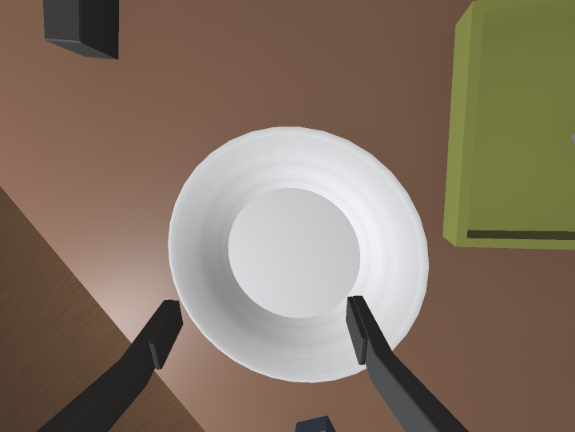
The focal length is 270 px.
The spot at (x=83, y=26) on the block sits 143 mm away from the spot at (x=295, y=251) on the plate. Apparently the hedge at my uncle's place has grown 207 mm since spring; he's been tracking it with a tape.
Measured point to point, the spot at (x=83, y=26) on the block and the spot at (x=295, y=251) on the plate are 143 mm apart.
